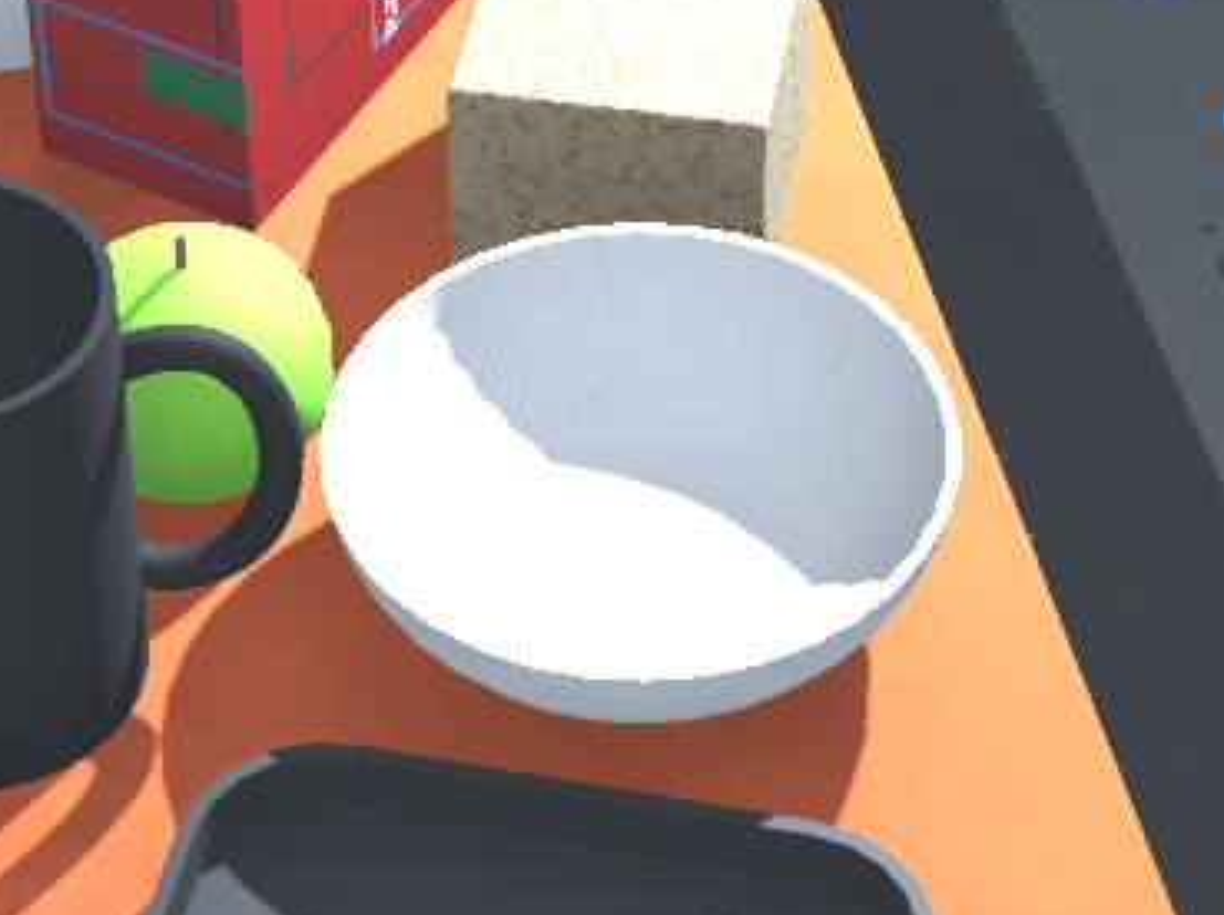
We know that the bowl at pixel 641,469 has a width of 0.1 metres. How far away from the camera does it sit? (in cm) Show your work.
True size ~ 10.0 cm (from the question)
Endpoints: (323, 472), (956, 472)
Size in the image = 956 - 323 = 633 px
Focal length ~ 5550 px
Depth = focal length * true size / size in the image = 5550 * 10.0 / 633 = 87.7 cm
